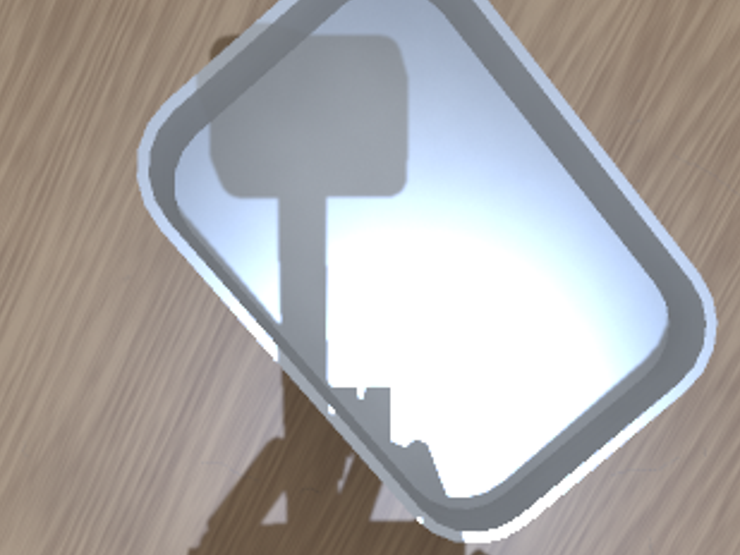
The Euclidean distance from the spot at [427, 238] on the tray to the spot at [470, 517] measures 94 millimetres.
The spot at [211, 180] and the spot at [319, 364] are 68 millimetres apart.
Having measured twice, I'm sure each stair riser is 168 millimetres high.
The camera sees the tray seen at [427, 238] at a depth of 265 millimetres.
